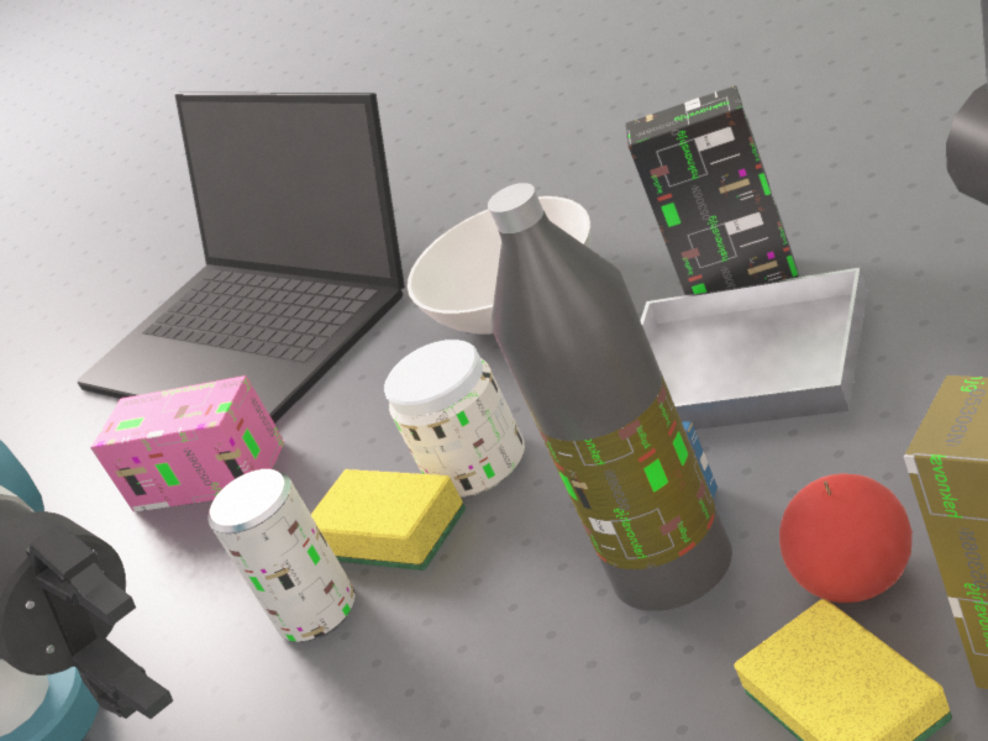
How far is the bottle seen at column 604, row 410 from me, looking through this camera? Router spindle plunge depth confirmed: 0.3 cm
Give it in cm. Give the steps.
True size ~ 8.5 cm
Opposite edges: (536, 423), (658, 367)
Size in the image = sqrt((658 - 536)**2 + (423 - 367)**2) = 134 px
Focal length ~ 1640 px
Distance = focal length * true size / size in the image = 1640 * 8.5 / 134 = 104.0 cm
